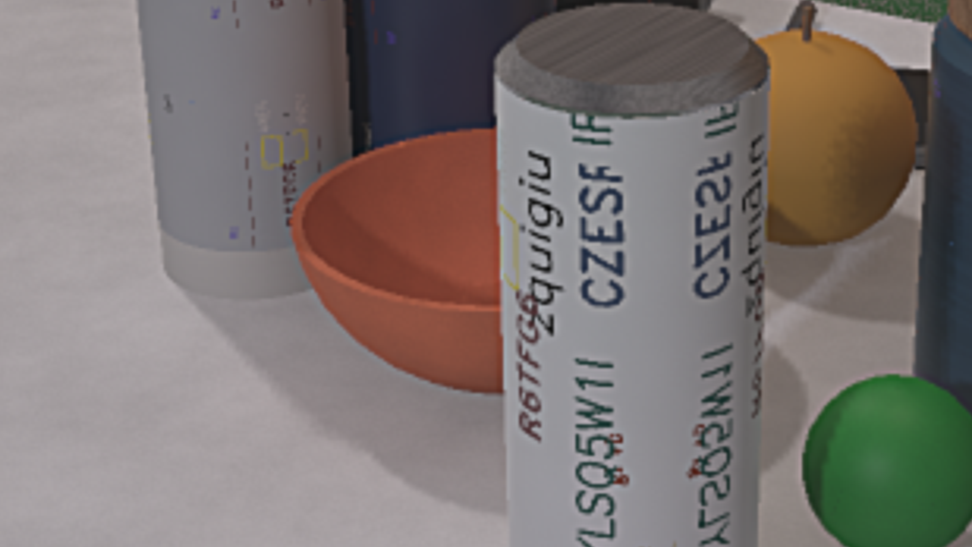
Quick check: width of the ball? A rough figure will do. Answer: 4cm.
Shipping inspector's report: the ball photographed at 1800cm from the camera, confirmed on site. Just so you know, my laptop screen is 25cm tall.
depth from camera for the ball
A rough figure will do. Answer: That 1800cm doesn't fit this picture. I'd estimate 46cm.
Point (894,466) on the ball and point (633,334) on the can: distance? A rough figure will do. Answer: 9cm.
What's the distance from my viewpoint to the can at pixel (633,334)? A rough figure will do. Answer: 41cm.
